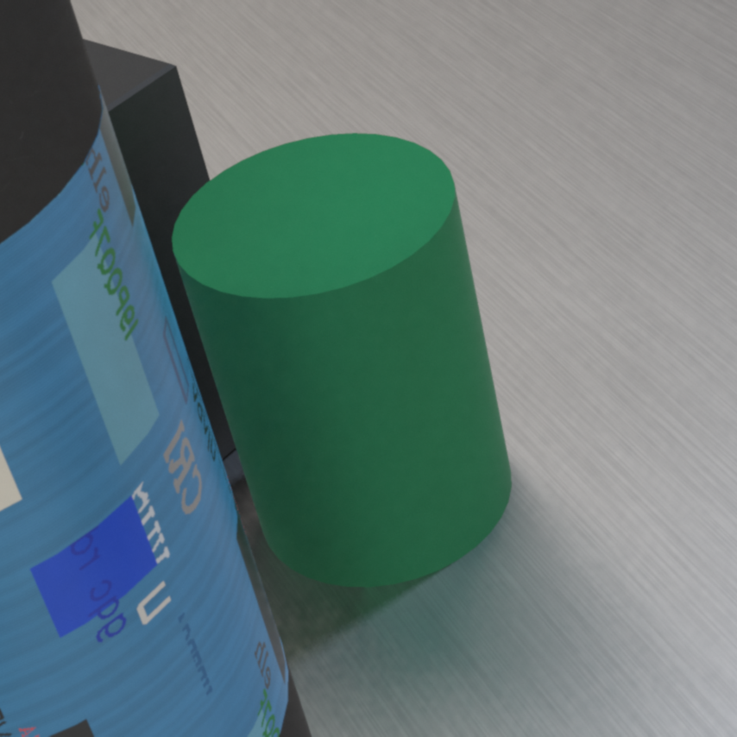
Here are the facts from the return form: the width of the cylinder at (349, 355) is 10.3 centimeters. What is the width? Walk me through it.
Physical size: about 10.3 cm, as given
No estimate is needed, so the answer is 10.3 cm.
